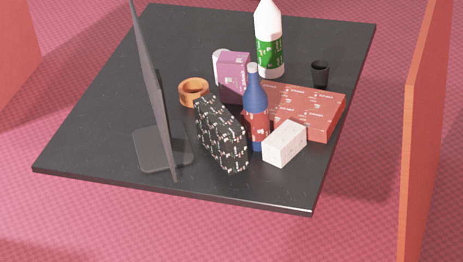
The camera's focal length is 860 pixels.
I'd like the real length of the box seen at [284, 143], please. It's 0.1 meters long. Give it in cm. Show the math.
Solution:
True span ≈ 10.0 cm (as stated)
No estimate is needed, so the answer is 10.0 cm.
